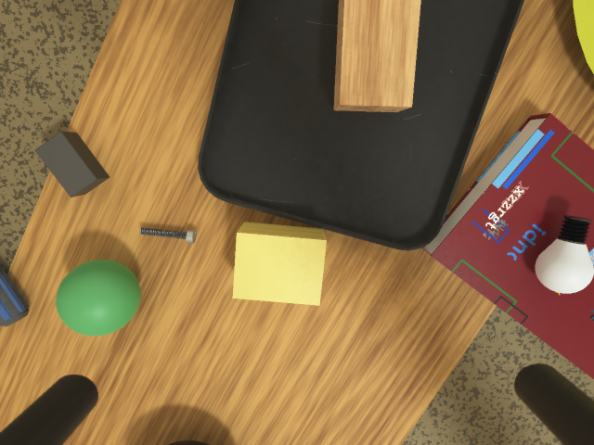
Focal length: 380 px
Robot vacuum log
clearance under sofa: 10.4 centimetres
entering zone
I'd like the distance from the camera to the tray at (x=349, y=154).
29.3 centimetres
